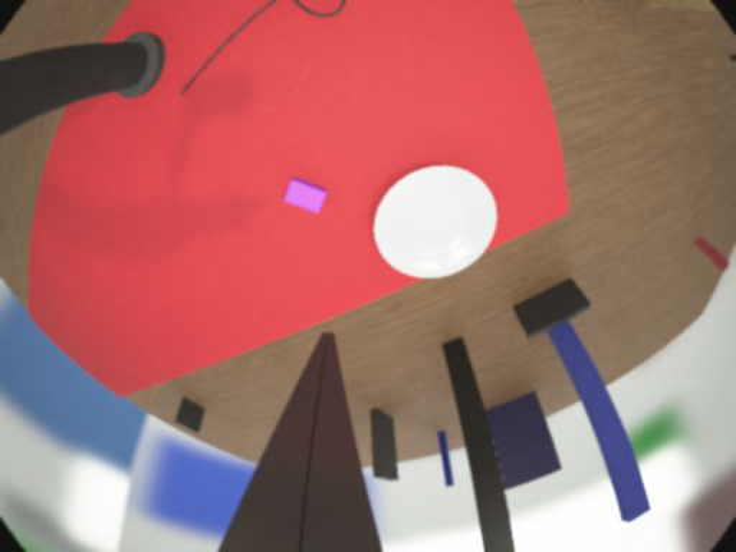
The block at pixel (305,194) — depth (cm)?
31 cm

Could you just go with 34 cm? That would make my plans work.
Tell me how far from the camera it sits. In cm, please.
31 cm

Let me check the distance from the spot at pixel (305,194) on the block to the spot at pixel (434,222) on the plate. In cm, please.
17 cm

